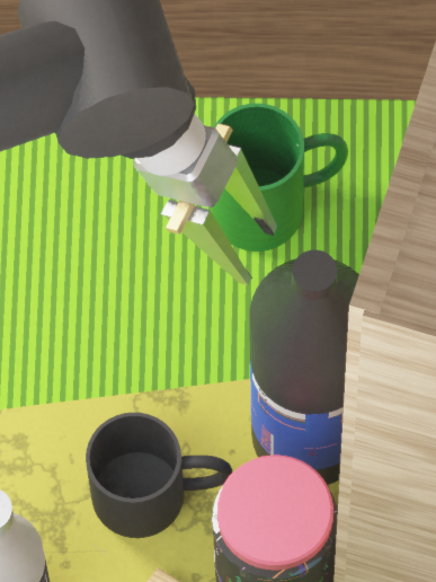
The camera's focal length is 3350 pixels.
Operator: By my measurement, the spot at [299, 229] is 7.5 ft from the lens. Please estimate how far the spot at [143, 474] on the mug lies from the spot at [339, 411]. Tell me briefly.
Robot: 0.6 ft
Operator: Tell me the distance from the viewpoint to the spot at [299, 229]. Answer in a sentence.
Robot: The stated value is 7.5 ft.
